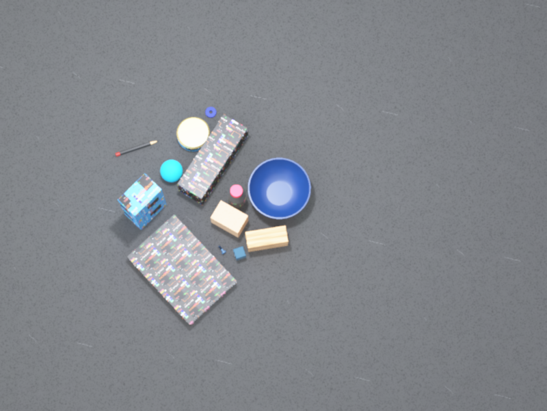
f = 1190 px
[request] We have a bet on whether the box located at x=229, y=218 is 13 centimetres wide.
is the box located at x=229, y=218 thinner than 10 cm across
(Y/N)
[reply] Y
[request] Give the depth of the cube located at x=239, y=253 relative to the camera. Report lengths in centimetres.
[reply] ~299 cm
